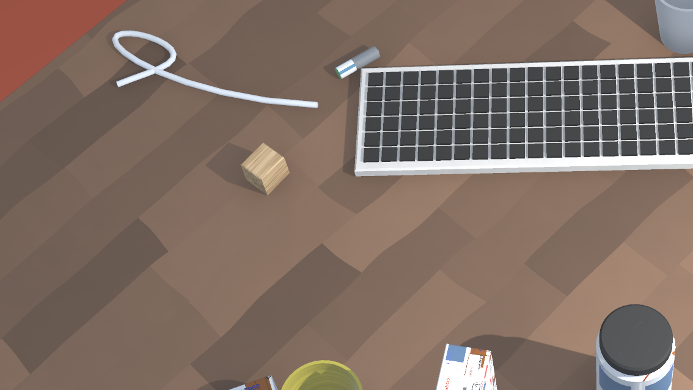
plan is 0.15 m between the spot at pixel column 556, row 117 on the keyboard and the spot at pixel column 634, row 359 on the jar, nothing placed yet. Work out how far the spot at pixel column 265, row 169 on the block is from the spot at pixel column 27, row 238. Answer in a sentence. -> They're about 0.27 m apart.
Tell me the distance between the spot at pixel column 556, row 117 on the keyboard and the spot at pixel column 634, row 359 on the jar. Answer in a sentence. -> It comes to 0.36 m.
